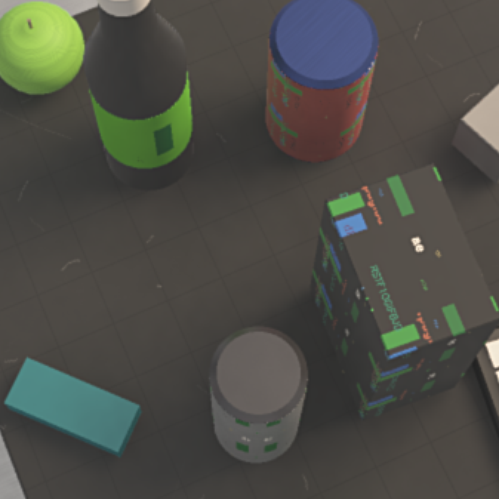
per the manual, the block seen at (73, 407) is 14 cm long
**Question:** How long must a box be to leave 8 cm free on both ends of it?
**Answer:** 30 cm

